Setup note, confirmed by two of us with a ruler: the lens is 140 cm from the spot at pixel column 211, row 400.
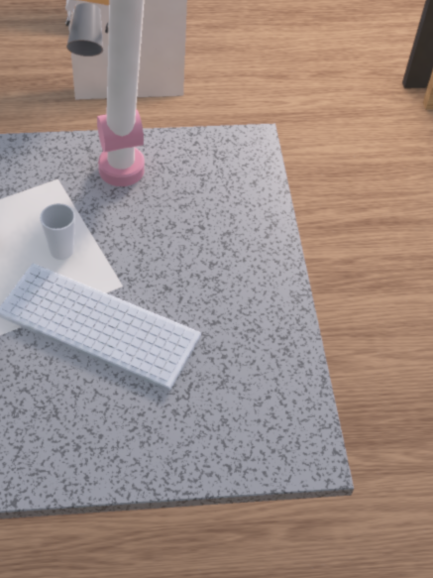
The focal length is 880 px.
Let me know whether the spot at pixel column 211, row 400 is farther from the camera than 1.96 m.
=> No
